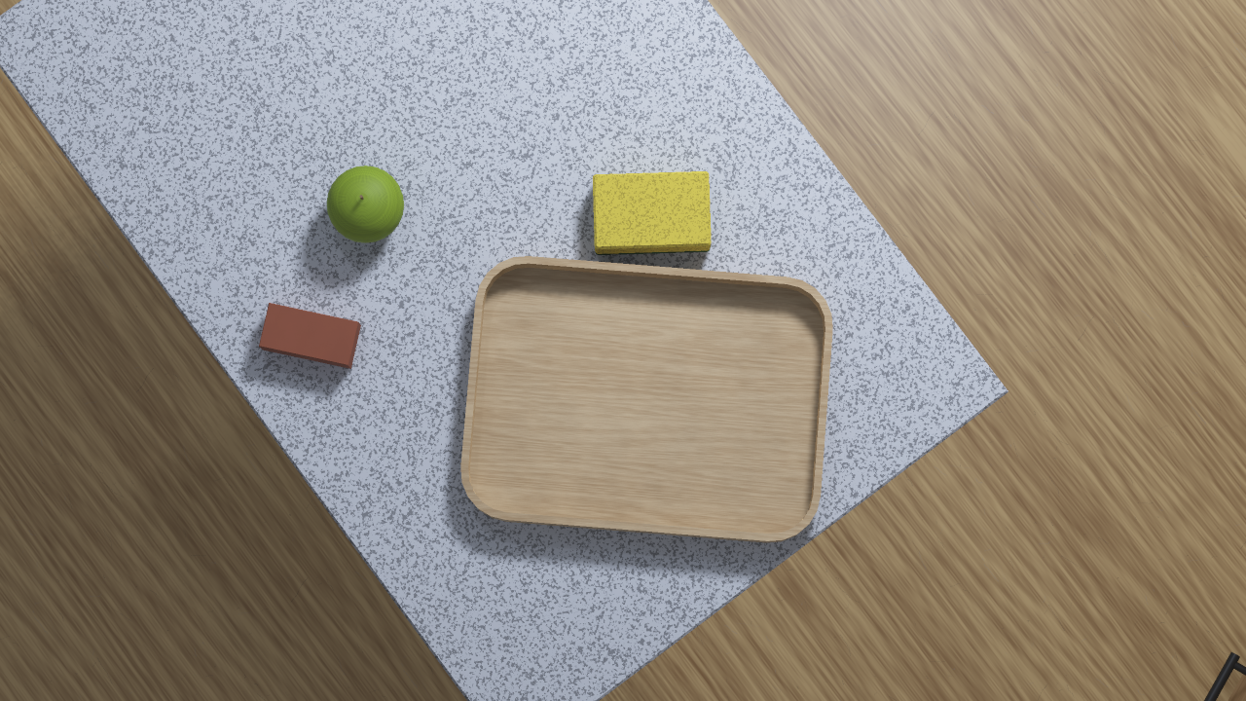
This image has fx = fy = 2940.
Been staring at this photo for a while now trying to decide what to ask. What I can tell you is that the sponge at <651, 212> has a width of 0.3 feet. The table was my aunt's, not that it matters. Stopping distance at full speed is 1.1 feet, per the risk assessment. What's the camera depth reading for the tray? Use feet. ~11 feet.
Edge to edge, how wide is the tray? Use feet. ~1.3 feet.
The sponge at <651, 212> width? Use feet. 0.3 feet.
